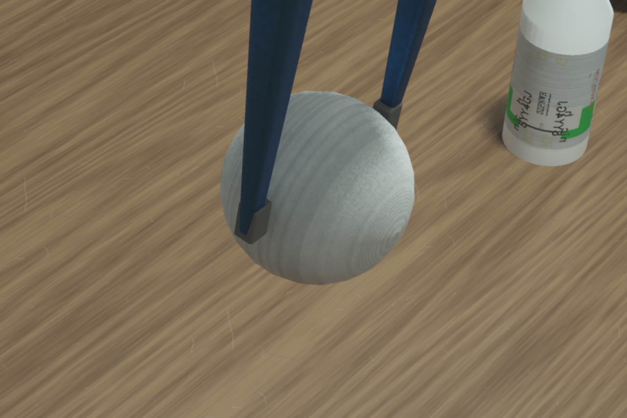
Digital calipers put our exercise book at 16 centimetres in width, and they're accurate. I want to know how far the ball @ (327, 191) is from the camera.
Depth: 47.9 centimetres.
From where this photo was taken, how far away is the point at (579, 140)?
Around 100.7 centimetres.
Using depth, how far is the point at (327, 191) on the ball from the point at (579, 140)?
I get 55.7 centimetres.
